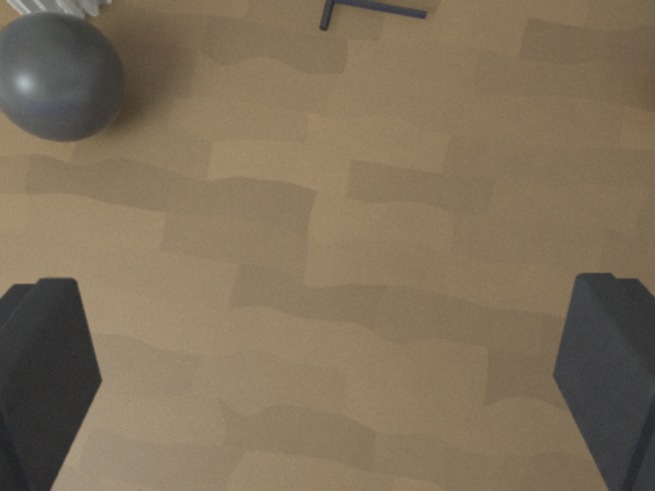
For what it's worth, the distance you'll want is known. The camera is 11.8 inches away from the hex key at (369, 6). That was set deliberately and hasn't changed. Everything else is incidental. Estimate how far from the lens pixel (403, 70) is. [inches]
11.7 inches.
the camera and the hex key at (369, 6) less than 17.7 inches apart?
Yep.
